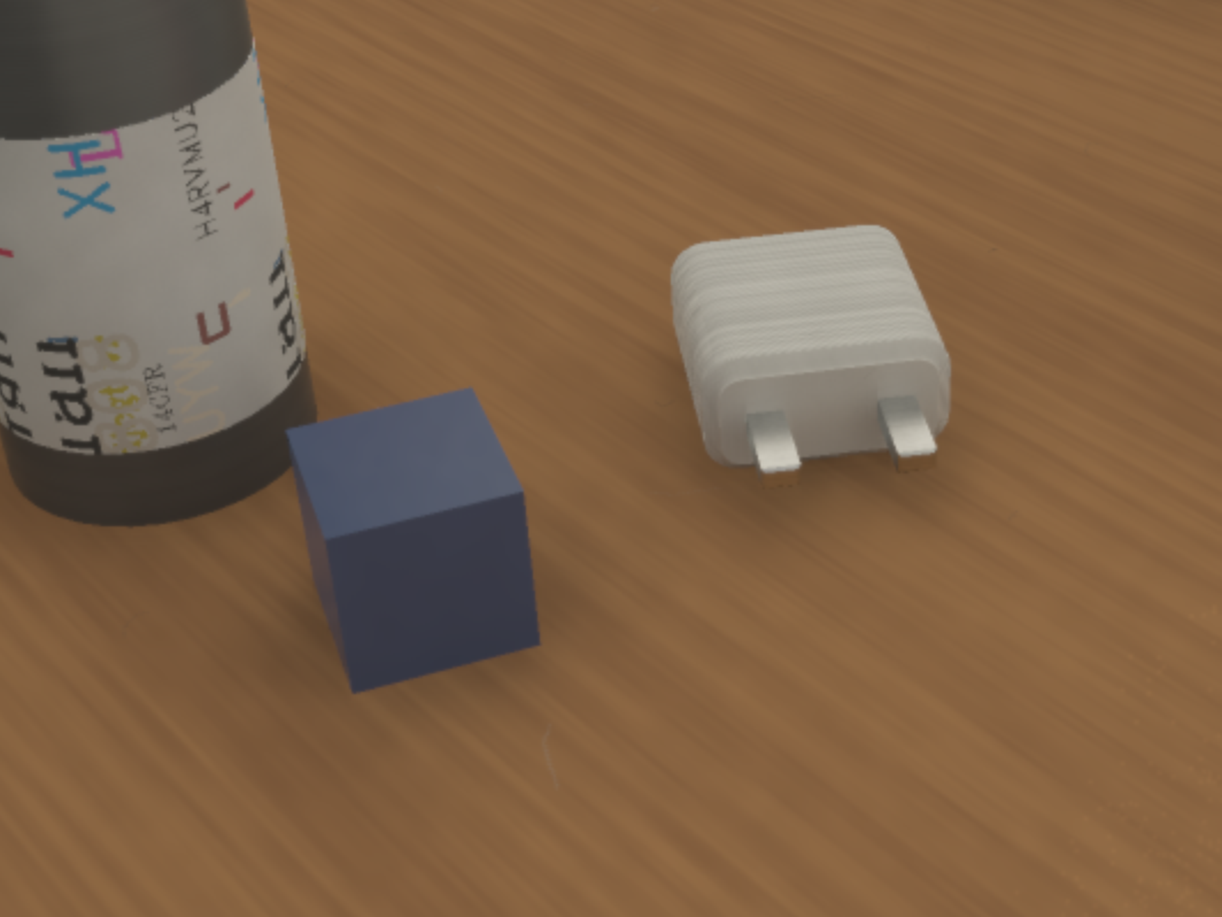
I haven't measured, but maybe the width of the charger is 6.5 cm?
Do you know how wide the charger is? 4.2 cm
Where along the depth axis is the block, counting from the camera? 30.8 cm
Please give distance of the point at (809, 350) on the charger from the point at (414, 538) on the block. 7.8 cm
